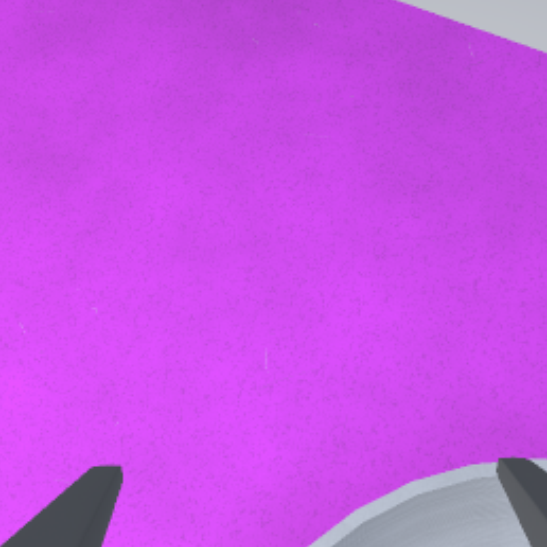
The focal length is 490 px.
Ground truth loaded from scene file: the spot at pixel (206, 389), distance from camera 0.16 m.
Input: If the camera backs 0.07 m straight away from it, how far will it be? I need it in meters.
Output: 0.23 m
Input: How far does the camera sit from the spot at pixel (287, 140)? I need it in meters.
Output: about 0.195 m
